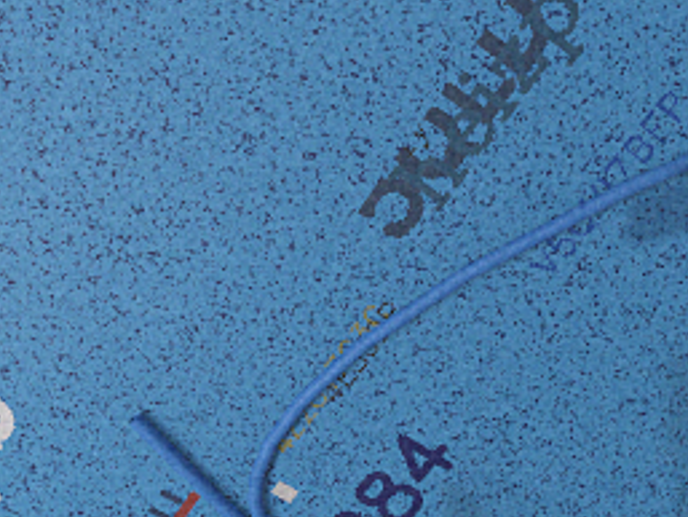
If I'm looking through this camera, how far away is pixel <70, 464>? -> Around 280 millimetres.
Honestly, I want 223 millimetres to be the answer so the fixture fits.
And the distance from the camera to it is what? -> Around 280 millimetres.
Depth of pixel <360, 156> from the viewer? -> Around 236 millimetres.
